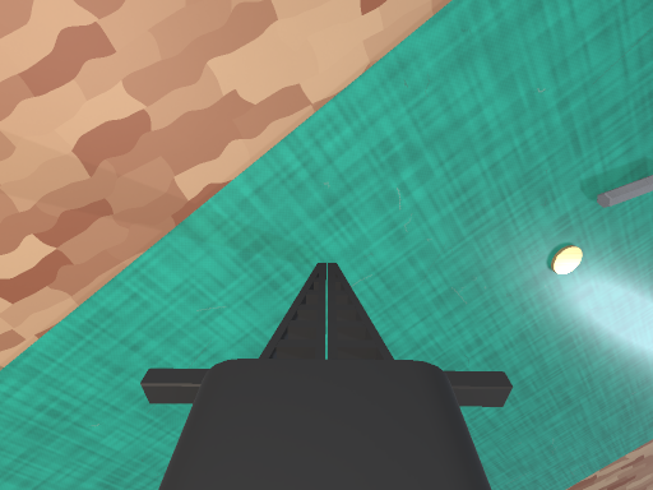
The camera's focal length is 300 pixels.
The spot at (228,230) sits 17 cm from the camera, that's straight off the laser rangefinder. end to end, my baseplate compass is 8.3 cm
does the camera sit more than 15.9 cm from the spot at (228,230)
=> yes
